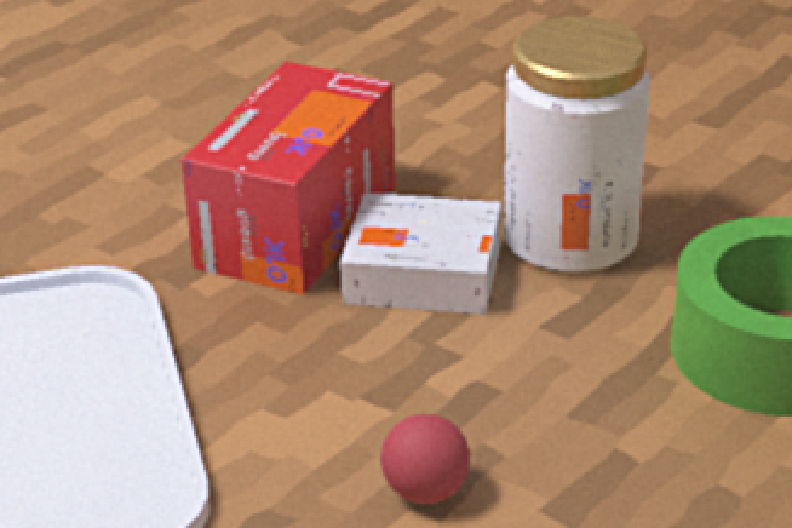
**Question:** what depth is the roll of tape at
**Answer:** 34.4 inches.

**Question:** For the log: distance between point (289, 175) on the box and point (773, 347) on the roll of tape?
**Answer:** 10.7 inches.

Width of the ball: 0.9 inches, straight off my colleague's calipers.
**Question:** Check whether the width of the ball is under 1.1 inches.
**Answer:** Yep.

